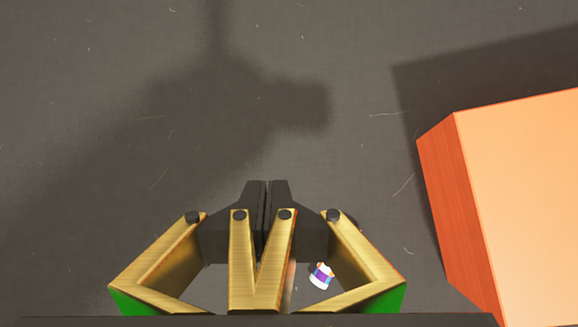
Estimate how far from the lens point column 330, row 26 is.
25.8 centimetres
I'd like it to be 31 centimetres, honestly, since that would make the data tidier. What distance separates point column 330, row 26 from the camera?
25.8 centimetres
